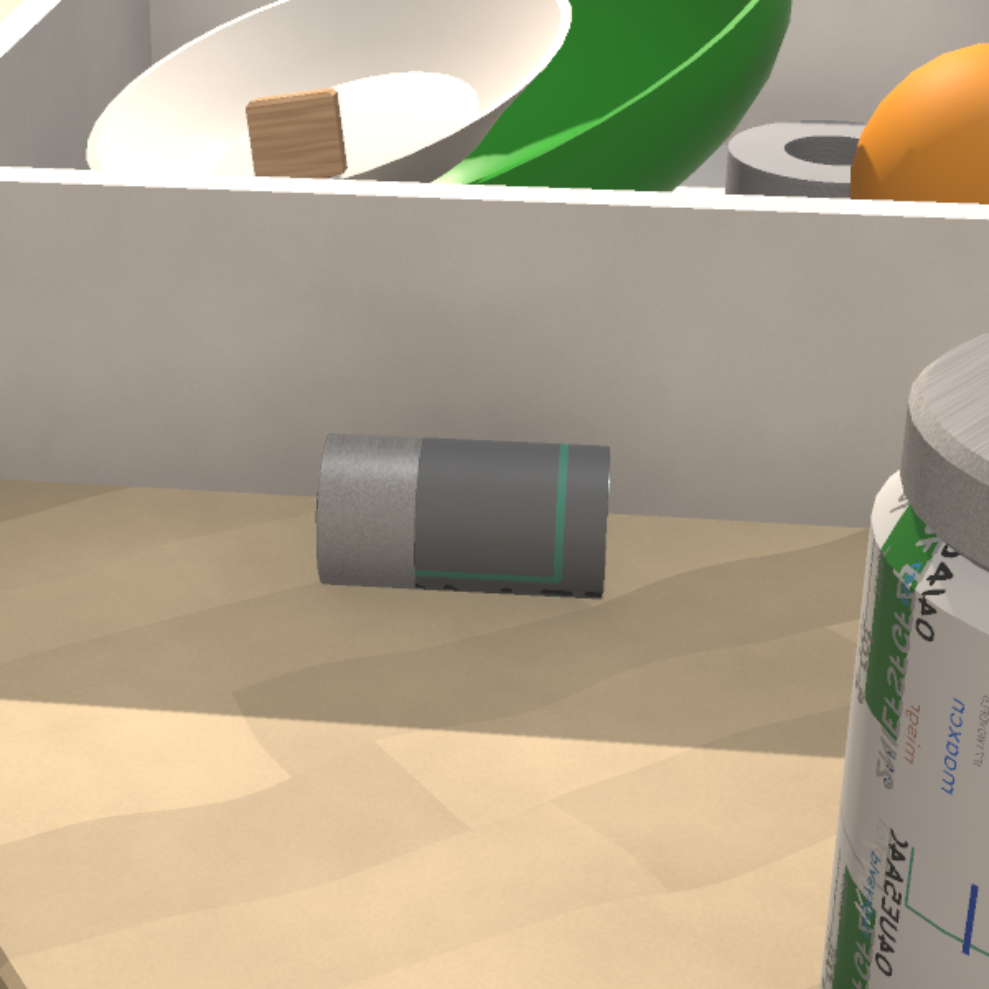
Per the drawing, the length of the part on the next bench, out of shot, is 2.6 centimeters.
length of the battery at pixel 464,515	6 centimeters
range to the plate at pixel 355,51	69 centimeters
